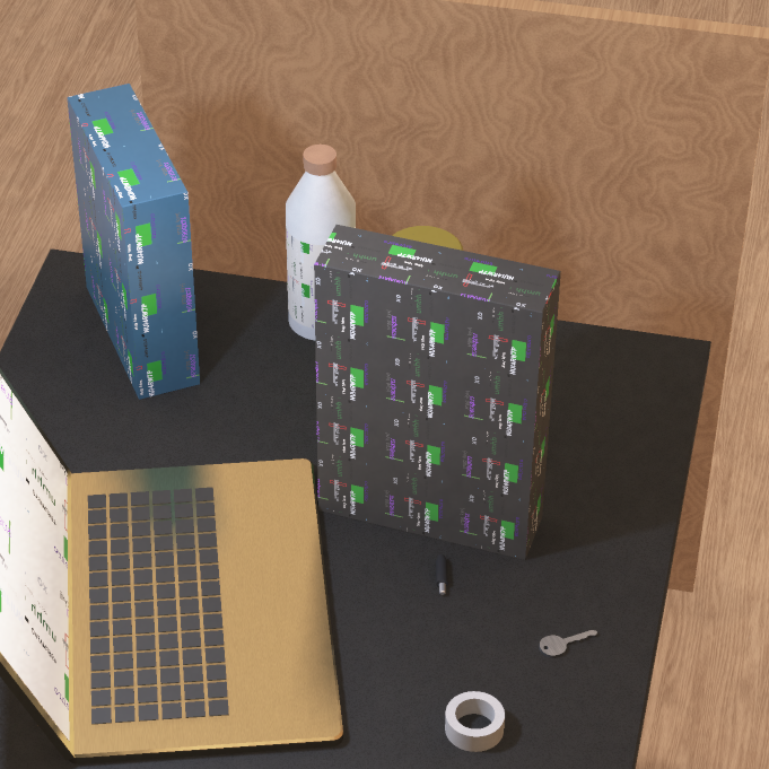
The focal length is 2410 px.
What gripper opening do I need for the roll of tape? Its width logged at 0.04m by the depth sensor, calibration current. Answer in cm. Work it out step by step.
Actual size = 4.0 cm (as stated)
So the width is 4.0 cm.
